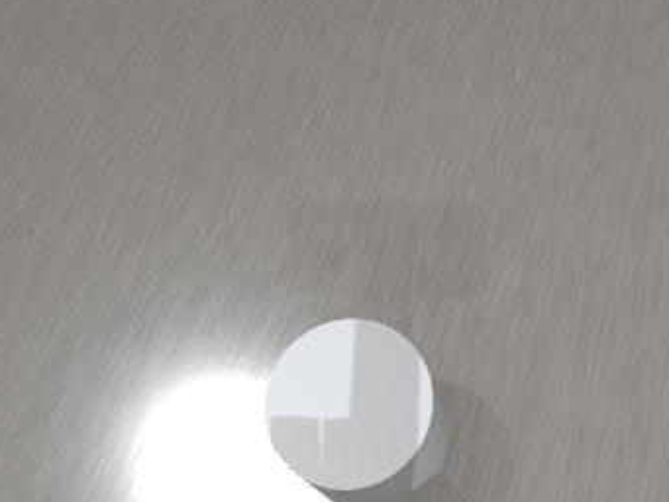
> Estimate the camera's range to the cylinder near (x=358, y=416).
The depth is 6.8 inches.
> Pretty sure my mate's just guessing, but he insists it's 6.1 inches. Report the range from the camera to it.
Maybe 6.8 inches.
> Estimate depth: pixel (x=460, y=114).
Close to 9.5 inches.
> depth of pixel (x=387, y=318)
8.5 inches.
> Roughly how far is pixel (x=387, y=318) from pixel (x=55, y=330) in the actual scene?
Just about 4.1 inches.
